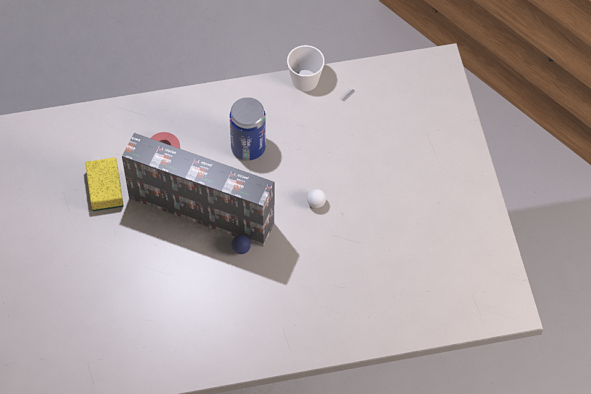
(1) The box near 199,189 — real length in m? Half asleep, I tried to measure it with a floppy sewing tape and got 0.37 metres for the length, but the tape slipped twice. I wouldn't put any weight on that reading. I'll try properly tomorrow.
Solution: My estimate is 0.32 metres.
